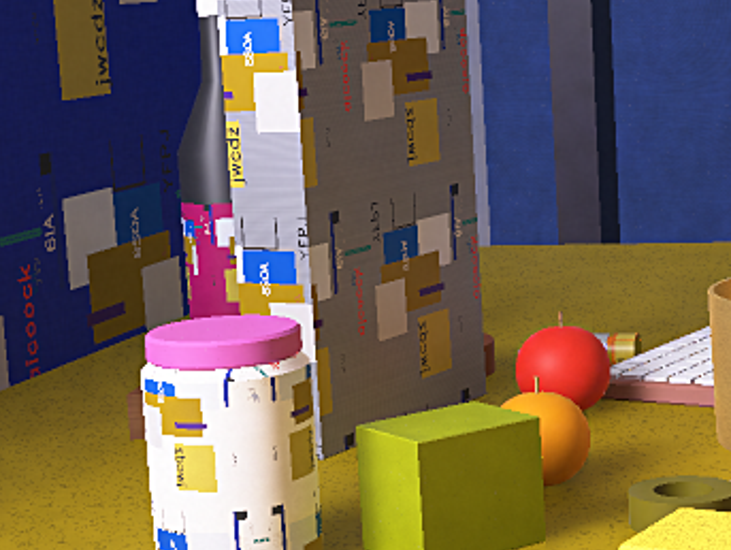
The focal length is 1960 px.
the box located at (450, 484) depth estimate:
100 centimeters
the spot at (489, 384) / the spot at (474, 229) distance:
13 centimeters
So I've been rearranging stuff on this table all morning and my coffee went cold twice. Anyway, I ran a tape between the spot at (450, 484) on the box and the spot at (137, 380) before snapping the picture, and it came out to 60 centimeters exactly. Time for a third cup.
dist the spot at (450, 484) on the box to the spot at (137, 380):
60 centimeters
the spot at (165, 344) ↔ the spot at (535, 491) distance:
21 centimeters
